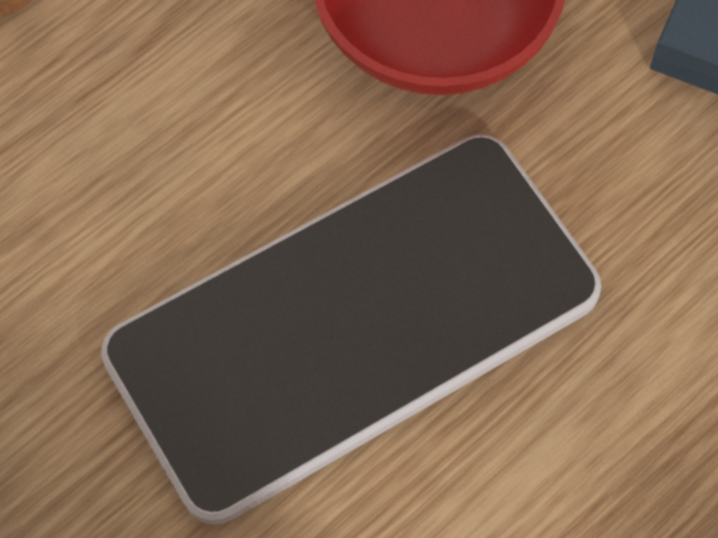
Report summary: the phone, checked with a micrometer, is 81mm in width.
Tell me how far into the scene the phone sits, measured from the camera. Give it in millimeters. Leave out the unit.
564

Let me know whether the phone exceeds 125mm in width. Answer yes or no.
No.

